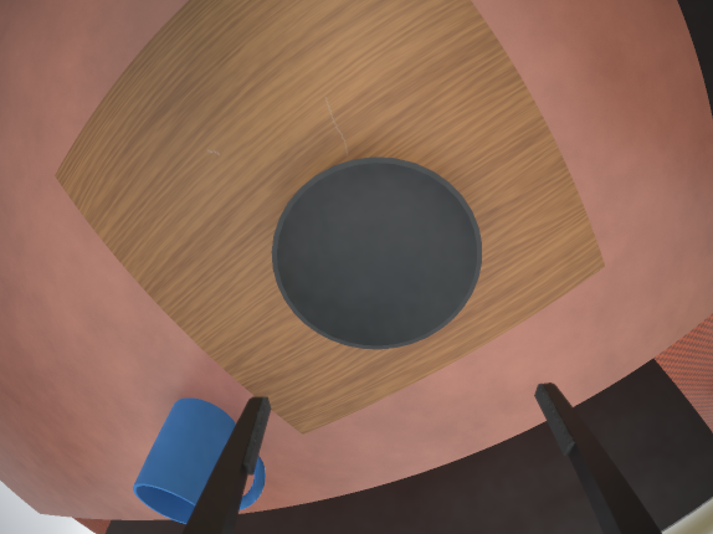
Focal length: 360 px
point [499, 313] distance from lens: 9.2 inches
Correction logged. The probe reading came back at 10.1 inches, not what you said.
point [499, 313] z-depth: 10.1 inches
